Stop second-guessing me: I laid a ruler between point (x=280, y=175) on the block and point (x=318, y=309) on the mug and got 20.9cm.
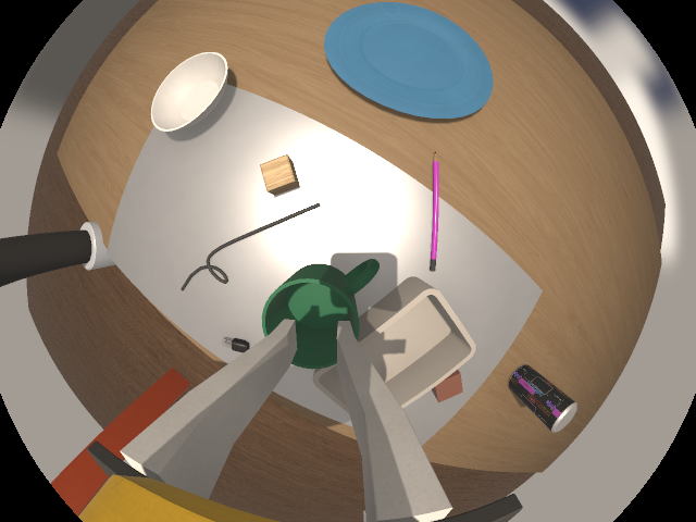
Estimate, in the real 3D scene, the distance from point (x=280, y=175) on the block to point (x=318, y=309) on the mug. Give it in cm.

20.9

